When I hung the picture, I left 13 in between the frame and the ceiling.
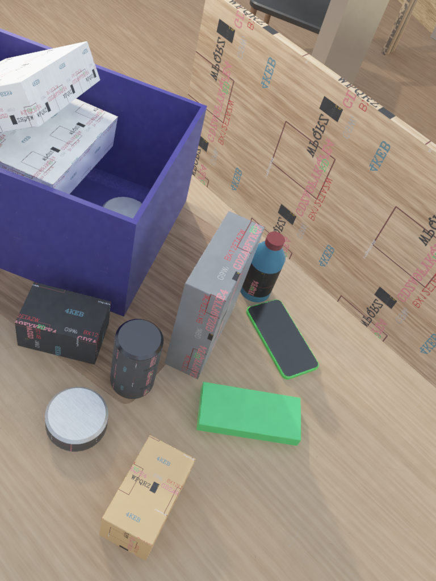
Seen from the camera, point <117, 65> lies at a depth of 112.2 in.
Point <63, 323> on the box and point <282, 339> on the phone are 14.1 in apart.
